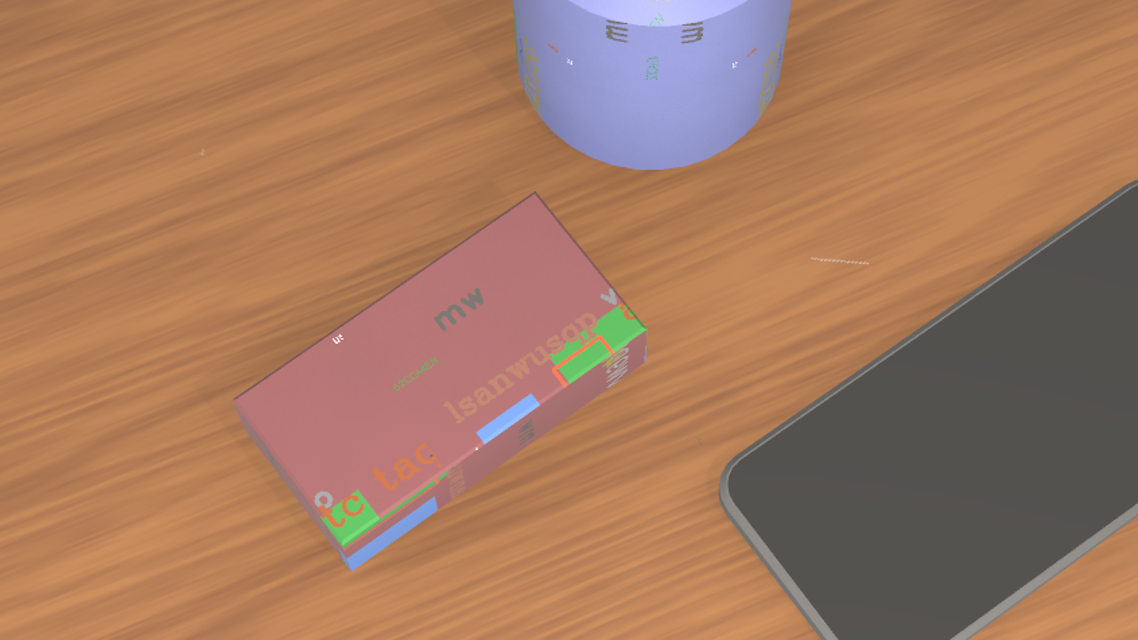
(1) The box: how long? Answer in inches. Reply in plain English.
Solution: Around 3.7 inches long.
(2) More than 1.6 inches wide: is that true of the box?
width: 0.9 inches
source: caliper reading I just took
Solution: no
